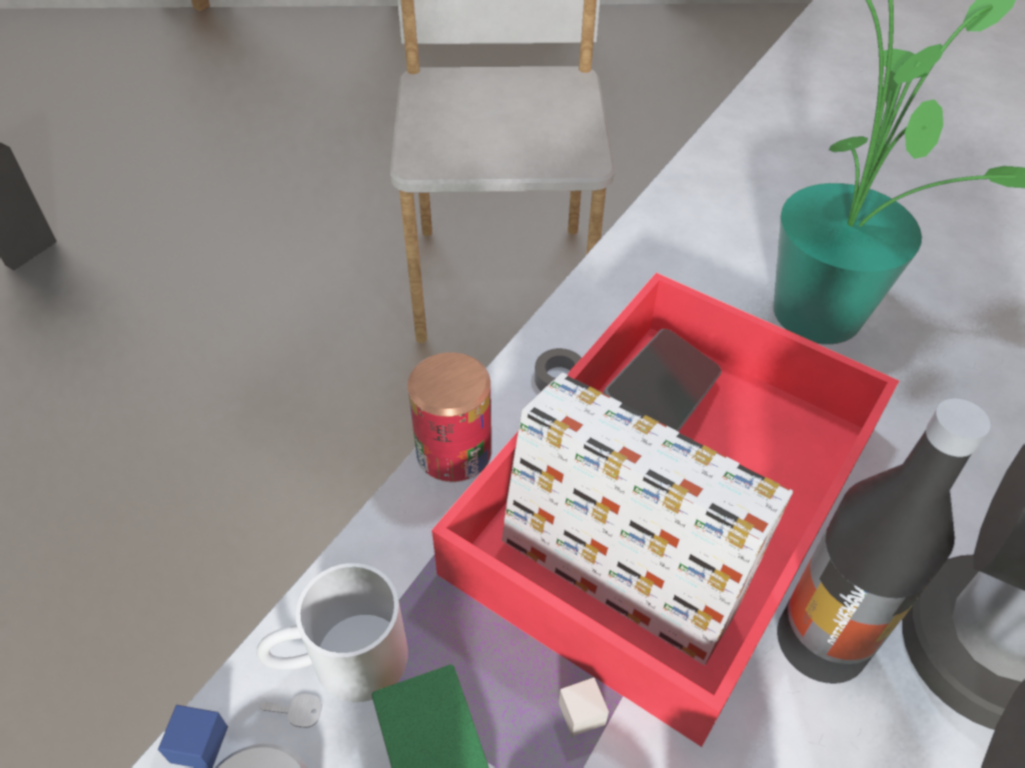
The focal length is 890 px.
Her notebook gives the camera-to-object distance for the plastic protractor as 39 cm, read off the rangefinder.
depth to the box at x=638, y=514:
67.2 cm
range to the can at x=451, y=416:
76.7 cm
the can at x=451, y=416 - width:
7 cm
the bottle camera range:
58.2 cm
